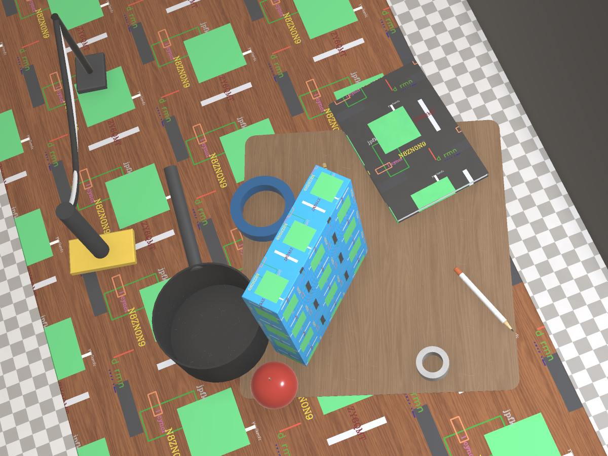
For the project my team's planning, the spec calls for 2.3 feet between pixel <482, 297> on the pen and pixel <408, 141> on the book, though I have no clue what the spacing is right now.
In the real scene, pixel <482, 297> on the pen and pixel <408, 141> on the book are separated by 1 foot, point to point.
